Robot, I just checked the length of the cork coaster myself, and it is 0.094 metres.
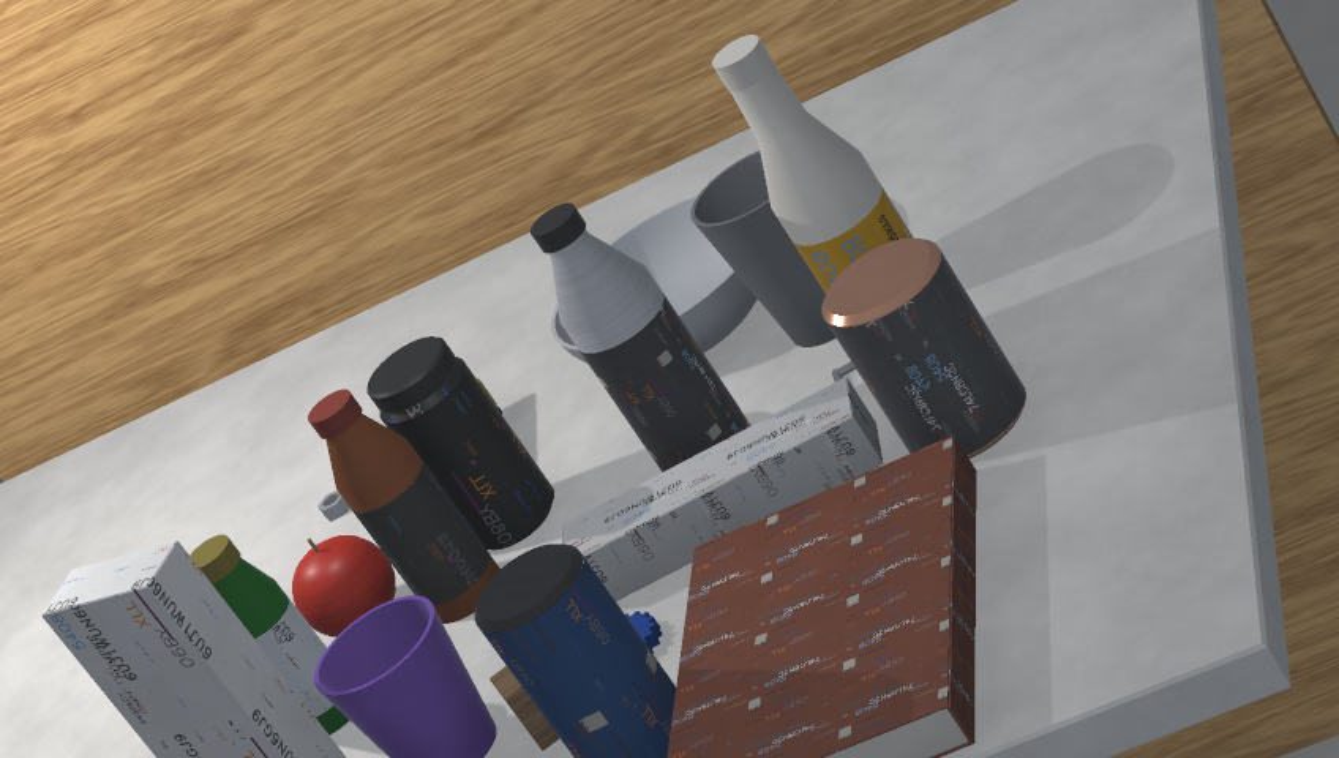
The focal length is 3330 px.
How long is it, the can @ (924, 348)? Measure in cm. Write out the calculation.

Depth ~ 183.6 cm
Endpoints: (864, 256), (987, 449)
Size in pixels = sqrt((987 - 864)**2 + (449 - 256)**2) = 229 px
True size = depth * size in pixels / focal length = 183.6 * 229 / 3330 = 12.6 cm
